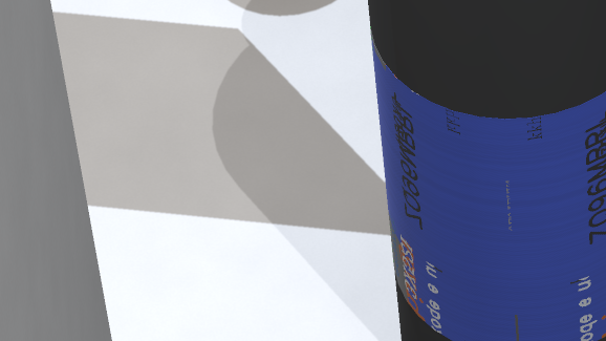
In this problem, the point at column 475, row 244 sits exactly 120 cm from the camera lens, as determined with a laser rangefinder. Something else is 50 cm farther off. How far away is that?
170 cm
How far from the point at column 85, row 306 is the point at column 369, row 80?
~22.9 cm
